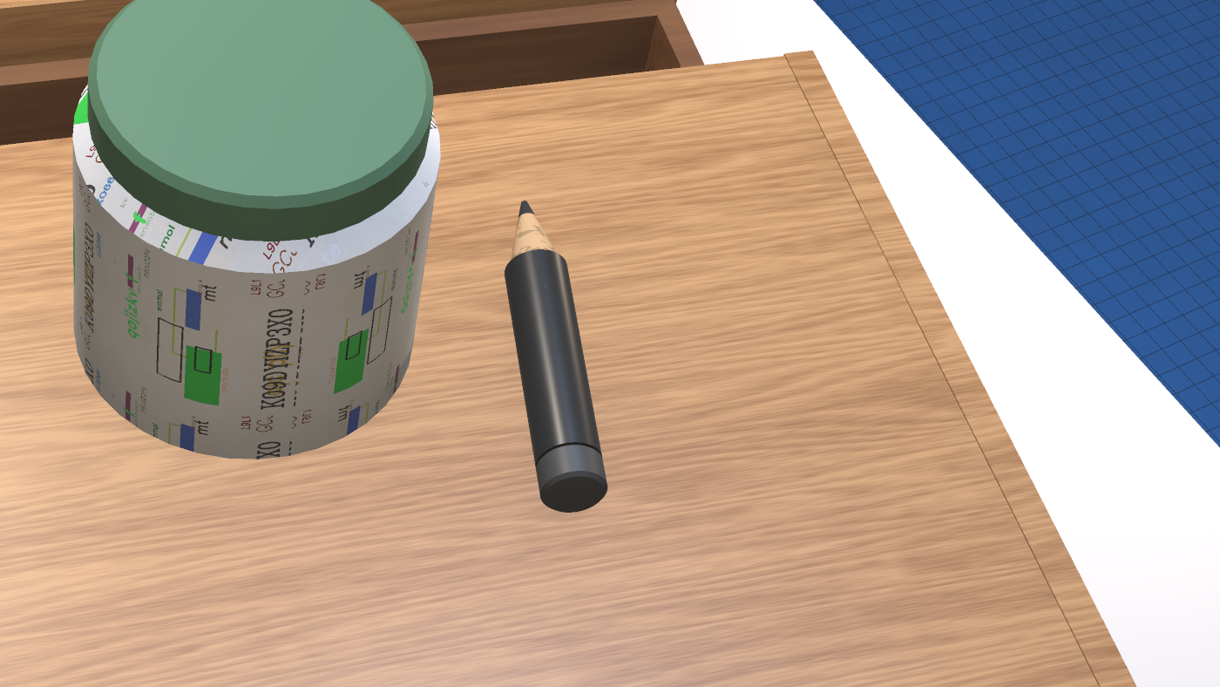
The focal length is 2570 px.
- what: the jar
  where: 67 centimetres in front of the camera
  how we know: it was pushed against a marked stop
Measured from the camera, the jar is 67 centimetres away.
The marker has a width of 2 centimetres.
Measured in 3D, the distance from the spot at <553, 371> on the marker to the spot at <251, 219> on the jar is 12.8 centimetres.
